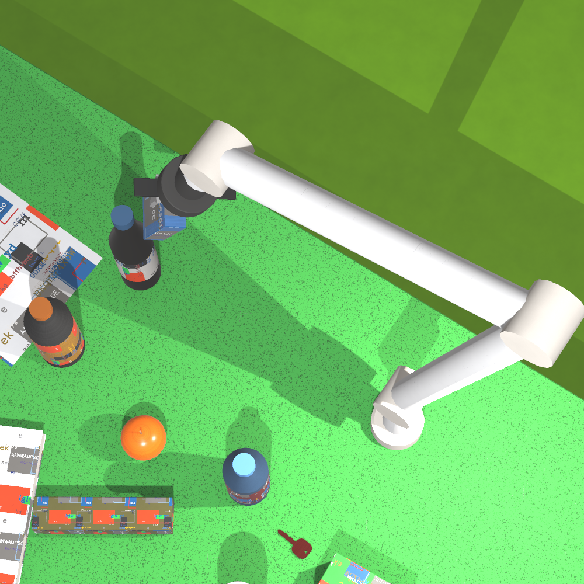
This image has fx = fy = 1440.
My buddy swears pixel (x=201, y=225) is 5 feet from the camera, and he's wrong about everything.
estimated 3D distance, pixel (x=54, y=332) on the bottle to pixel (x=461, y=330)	2 feet
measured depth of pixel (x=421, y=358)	7 feet
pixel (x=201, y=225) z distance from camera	7 feet
